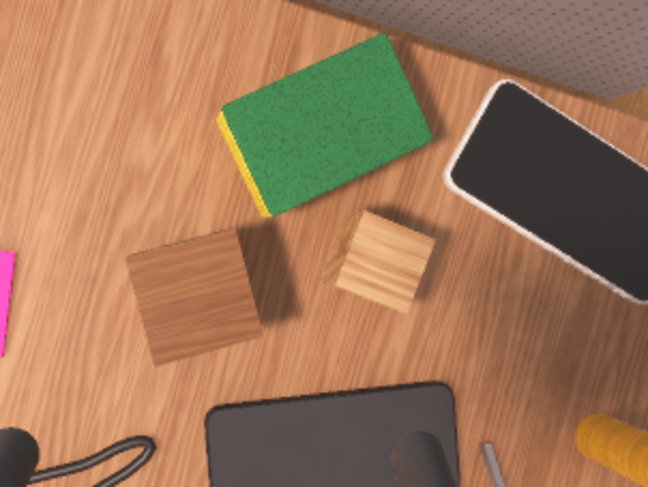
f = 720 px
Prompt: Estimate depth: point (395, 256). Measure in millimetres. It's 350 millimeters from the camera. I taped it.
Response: 350

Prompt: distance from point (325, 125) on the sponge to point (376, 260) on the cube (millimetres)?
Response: 69

